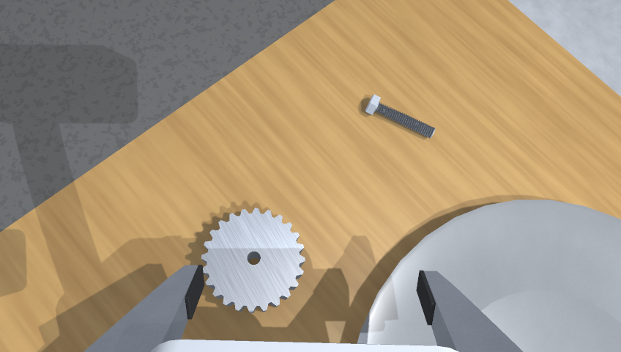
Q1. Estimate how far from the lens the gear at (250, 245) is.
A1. 0.222 meters

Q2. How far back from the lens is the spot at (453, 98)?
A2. 0.294 meters

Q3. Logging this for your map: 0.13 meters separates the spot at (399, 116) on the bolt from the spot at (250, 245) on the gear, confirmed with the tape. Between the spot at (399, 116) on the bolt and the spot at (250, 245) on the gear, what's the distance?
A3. 0.13 meters

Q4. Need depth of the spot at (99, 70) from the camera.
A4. 0.277 meters

